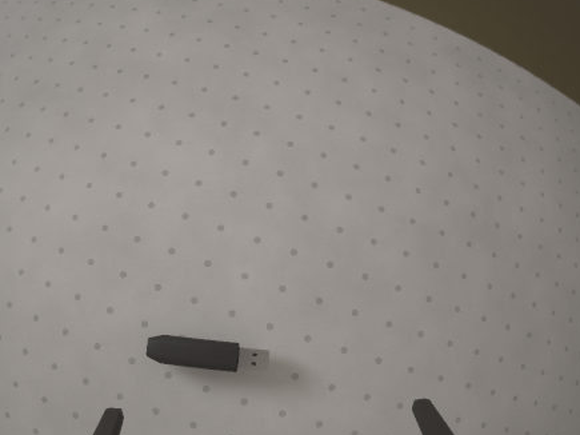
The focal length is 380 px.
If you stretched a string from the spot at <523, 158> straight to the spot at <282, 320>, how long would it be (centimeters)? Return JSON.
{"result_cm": 17.5}
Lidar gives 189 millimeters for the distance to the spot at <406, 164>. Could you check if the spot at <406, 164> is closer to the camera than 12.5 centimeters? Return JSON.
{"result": false}
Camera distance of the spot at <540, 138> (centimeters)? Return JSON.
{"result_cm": 21.4}
